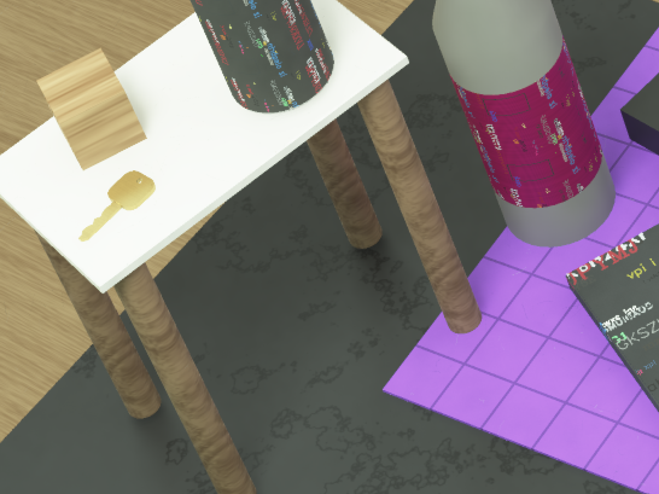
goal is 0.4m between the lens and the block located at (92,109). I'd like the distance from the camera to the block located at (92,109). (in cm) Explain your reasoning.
True size ≈ 4.3 cm
Edge pixels: (60, 125), (124, 93)
Apparent size = sqrt((124 - 60)^2 + (125 - 93)^2) = 72 px
Focal length ≈ 3890 px
Distance from the camera = focal length * true size / apparent size = 3890 * 4.3 / 72 = 232.3 cm
